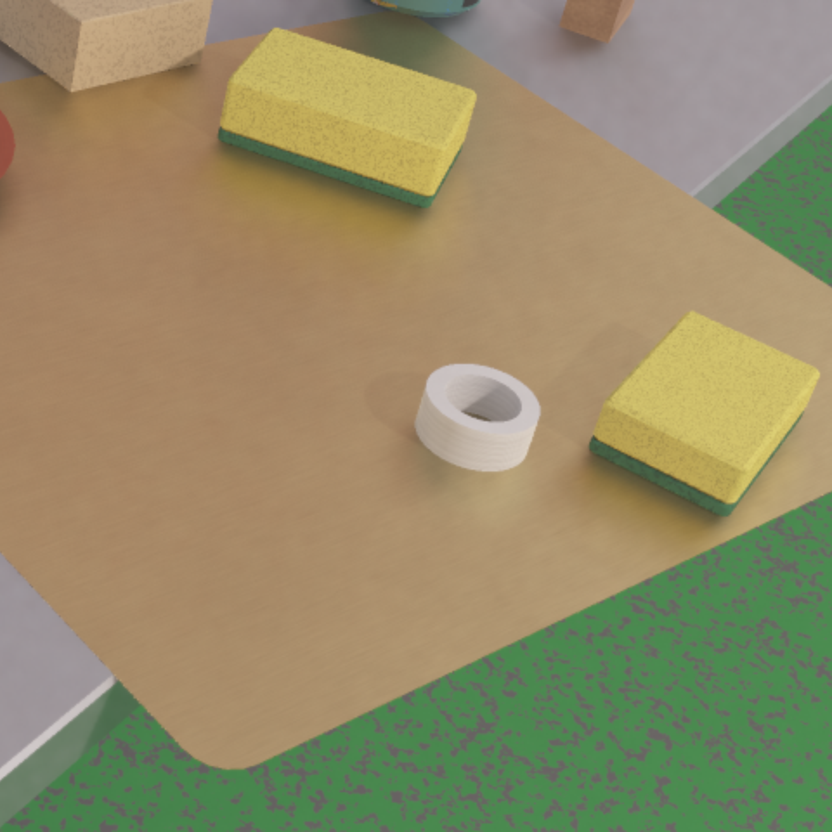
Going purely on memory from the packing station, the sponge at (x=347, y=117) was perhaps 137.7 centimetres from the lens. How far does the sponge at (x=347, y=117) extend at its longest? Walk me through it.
Depth ≈ 94.6 cm
Opposite edges: (231, 78), (458, 152)
Size in the image = √((458 - 231)² + (152 - 78)²) = 239 px
Focal length ≈ 1960 px
True size = depth · size in the image / focal length = 94.6 · 239 / 1960 = 11.5 cm
